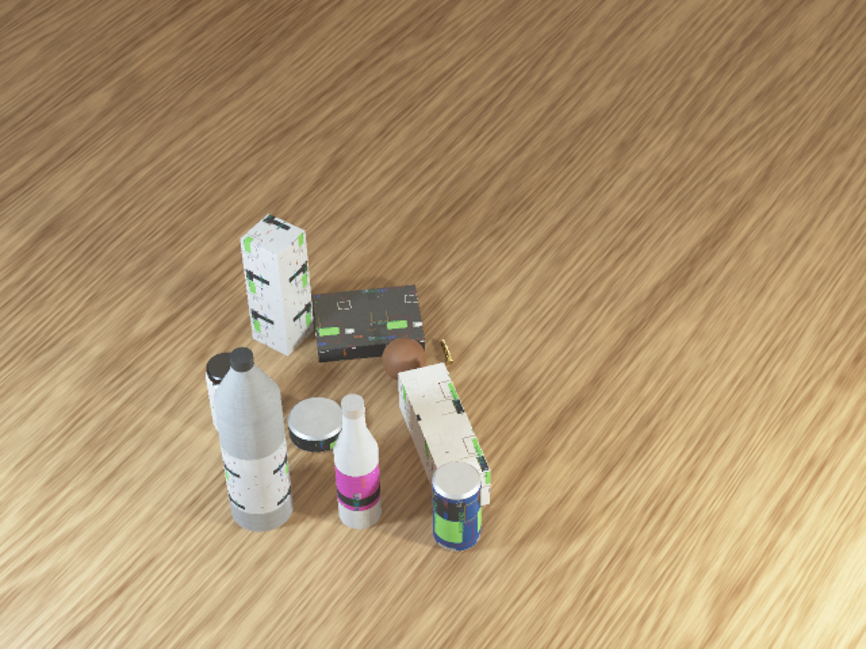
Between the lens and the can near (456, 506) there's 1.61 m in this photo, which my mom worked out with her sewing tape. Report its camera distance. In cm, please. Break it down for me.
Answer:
Depth: about 161.0 cm, as given
No estimate is needed, so the answer is 161.0 cm.
